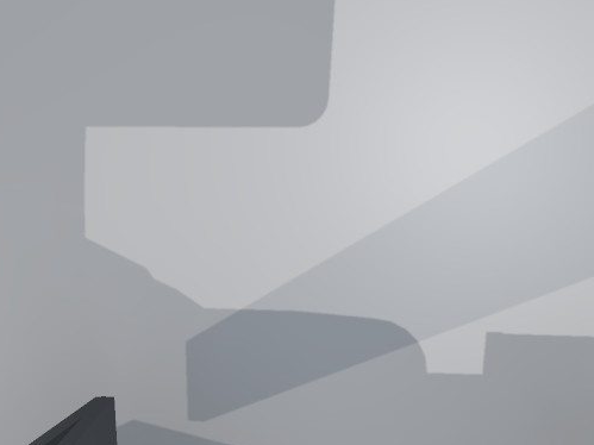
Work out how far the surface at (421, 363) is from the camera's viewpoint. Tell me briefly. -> 4.4 inches or so.
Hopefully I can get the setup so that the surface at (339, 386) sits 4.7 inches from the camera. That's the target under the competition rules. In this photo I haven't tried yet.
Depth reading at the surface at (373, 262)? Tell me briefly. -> Close to 4.2 inches.
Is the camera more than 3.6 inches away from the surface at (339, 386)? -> Yes.
